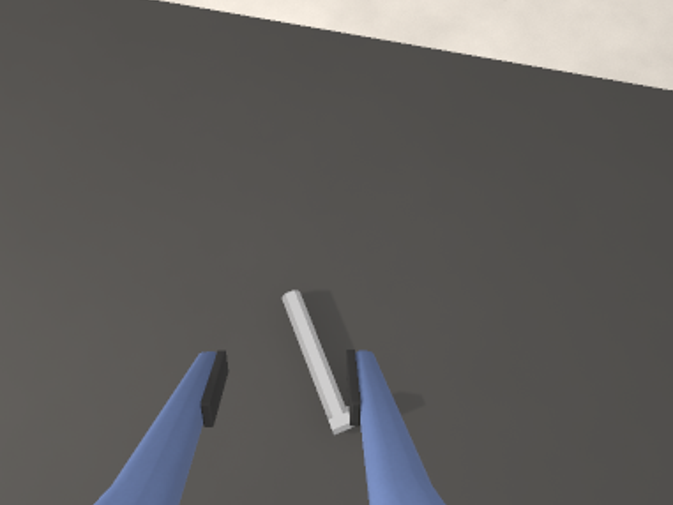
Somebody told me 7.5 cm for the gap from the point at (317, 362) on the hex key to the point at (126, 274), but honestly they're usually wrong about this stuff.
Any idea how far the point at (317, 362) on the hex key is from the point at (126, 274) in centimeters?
About 10.2 cm

